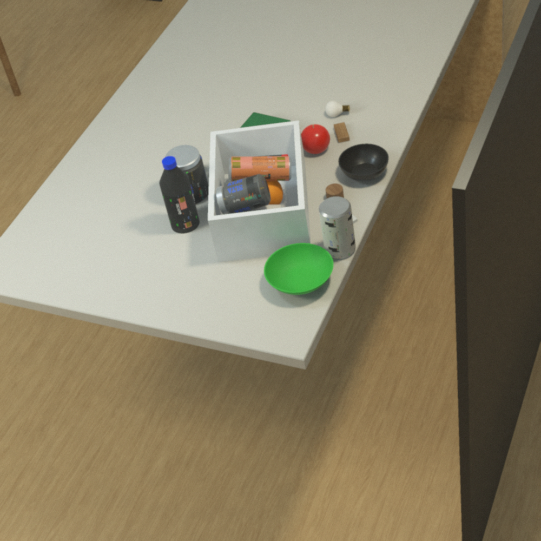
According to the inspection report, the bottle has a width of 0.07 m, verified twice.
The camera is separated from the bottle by 2.55 m.
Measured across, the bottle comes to 0.07 m.
